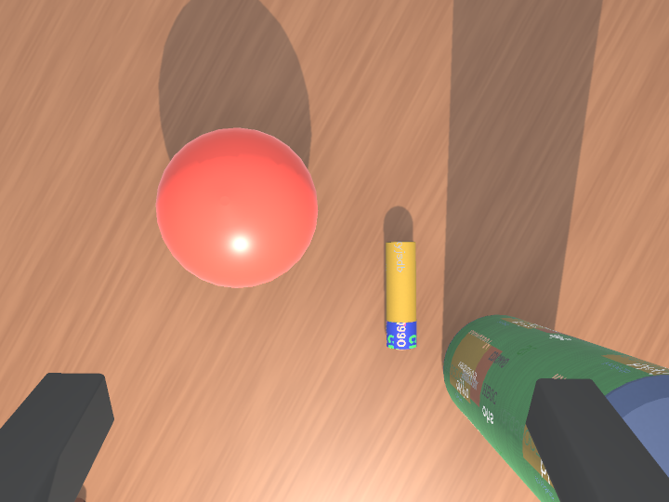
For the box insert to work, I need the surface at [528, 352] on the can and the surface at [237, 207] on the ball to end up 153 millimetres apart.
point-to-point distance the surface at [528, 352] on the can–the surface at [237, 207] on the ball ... 113 millimetres
